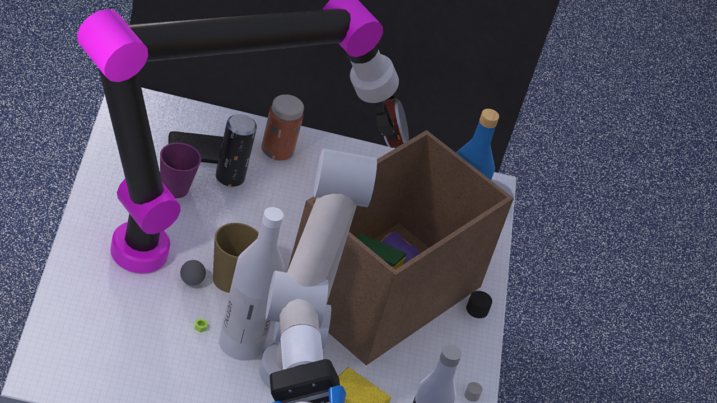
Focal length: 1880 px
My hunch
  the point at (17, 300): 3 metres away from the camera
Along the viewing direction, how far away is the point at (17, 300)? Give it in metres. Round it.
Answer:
4 metres.
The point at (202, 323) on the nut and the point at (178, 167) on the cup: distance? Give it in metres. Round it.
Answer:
0.3 metres.
